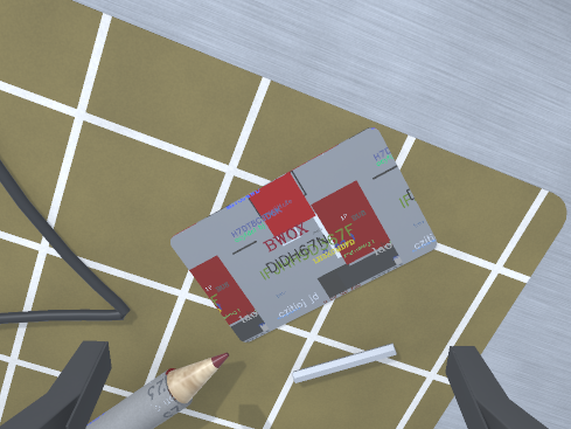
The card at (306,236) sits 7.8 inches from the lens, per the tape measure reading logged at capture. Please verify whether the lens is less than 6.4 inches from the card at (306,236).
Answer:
Nope
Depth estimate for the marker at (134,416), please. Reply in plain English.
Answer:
In camera coordinates, the marker at (134,416) has a depth of 8.3 inches.
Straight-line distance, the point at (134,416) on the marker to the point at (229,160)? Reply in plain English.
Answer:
From the point at (134,416) on the marker to the point at (229,160) it is 4.2 inches.
